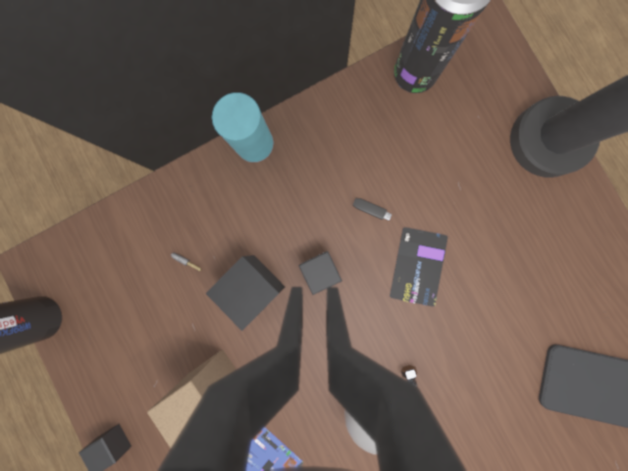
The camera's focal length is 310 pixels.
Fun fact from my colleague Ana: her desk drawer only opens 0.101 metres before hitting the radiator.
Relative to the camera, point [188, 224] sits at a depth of 0.375 metres.
